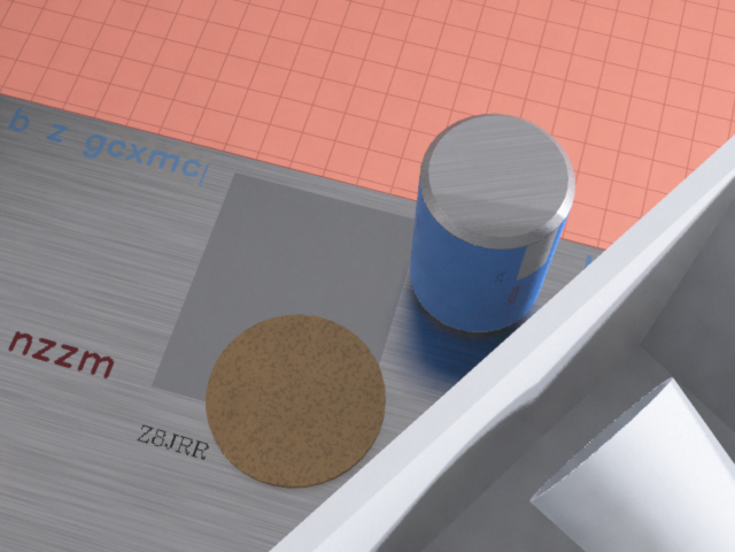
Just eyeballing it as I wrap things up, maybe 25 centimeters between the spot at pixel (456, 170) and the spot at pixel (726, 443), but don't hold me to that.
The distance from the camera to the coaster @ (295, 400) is 58.2 centimeters.
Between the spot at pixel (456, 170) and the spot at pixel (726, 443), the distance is 20.8 centimeters.
